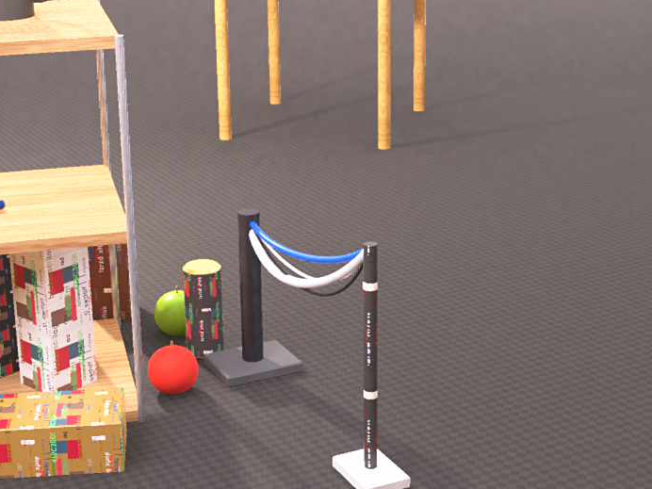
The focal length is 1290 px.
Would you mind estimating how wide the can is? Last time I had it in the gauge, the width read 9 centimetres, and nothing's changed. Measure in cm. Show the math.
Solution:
True size ≈ 9.0 cm (from the question)
No estimate is needed, so the answer is 9.0 cm.
